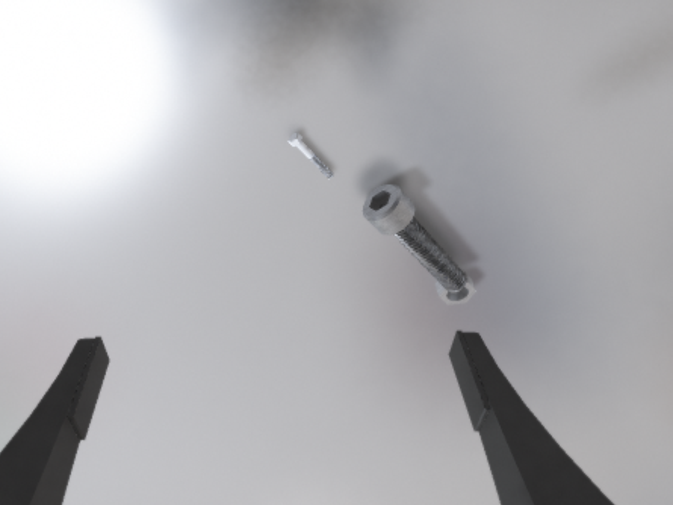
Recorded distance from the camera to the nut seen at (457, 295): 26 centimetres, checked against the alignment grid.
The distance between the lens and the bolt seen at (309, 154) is 19.1 centimetres.
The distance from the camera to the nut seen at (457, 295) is 26 centimetres.
